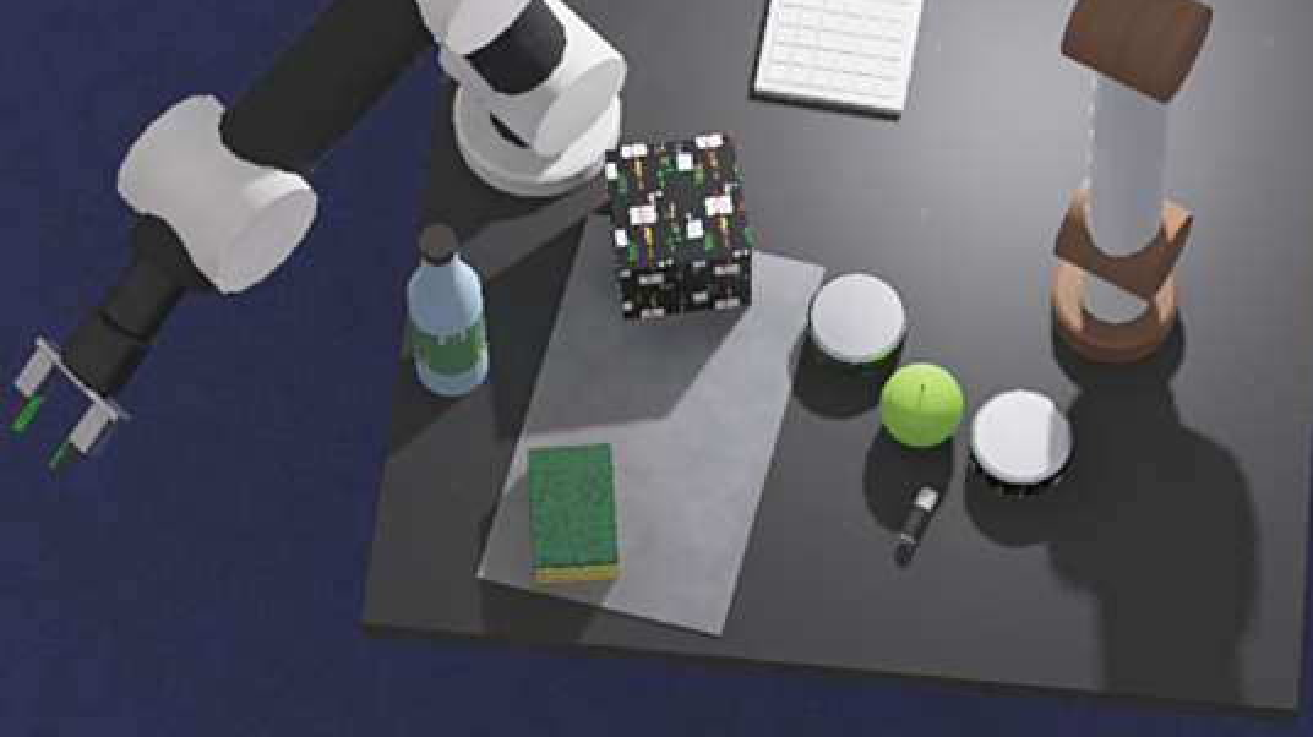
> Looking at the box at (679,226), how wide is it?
I'd estimate 0.11 m.
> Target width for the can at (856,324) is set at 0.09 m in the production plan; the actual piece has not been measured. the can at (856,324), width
0.08 m, roughly.
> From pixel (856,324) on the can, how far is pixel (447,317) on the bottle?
Somewhere around 0.36 m.
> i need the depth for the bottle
4.22 m, roughly.
